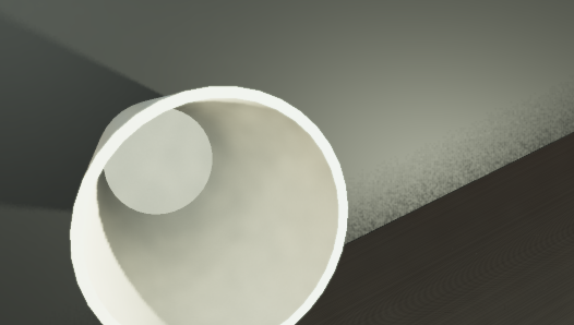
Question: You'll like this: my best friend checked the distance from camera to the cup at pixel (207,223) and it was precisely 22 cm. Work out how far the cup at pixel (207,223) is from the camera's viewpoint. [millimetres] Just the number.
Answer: 220

